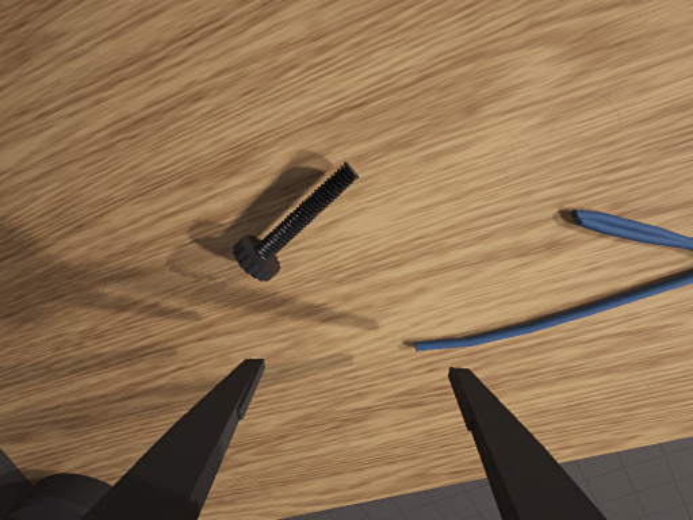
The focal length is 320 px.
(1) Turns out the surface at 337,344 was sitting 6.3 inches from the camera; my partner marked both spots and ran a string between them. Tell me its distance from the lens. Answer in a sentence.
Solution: The camera is 6.3 inches from the surface at 337,344.
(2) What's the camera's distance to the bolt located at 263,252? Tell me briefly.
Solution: 5.2 inches.
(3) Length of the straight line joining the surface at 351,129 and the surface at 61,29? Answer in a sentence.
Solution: It comes to 4.6 inches.
